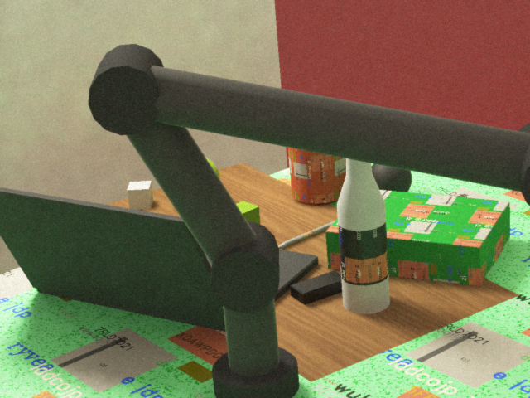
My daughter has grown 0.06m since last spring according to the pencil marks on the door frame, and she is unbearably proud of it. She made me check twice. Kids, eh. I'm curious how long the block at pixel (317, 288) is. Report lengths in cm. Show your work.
Distance from the camera ≈ 175.6 cm
Edges: (292, 296), (341, 280)
Size in the image = √((341 - 292)² + (296 - 280)²) = 52 px
Focal length ≈ 1350 px
Real size = distance from the camera × size in the image / focal length = 175.6 × 52 / 1350 = 6.8 cm
